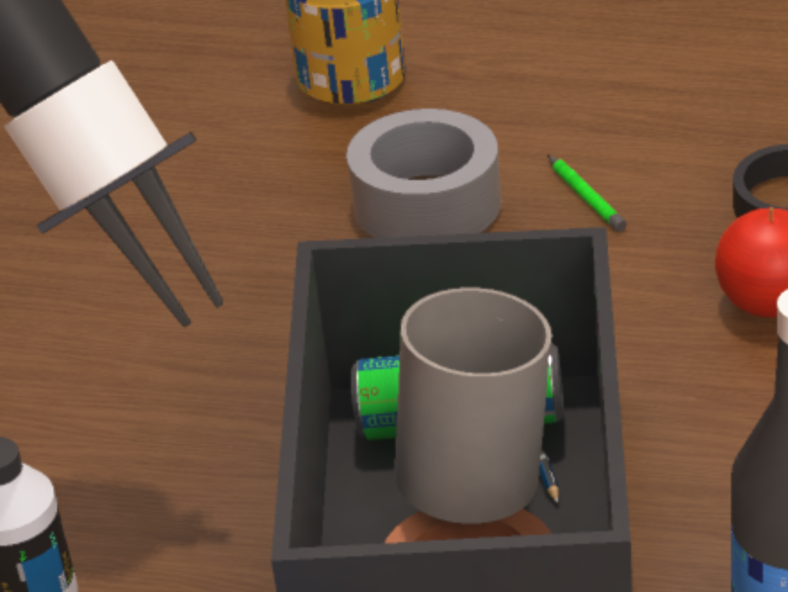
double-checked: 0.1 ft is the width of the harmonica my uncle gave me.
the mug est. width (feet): 0.3
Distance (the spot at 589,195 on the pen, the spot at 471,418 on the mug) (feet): 1.4
